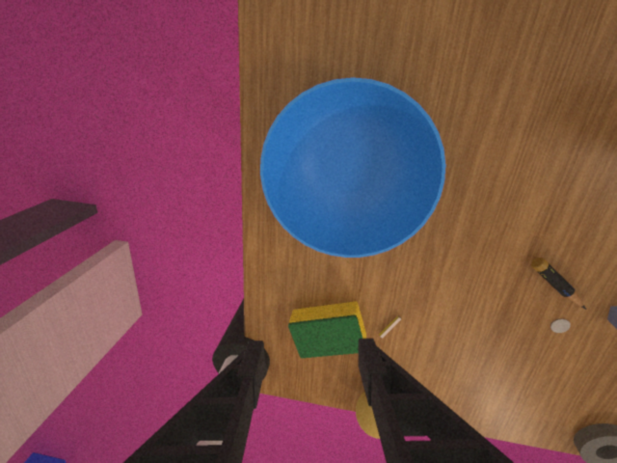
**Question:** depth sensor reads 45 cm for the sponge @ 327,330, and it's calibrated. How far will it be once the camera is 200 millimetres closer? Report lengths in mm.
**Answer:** 250 millimetres.

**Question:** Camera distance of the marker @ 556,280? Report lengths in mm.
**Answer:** 388 millimetres.

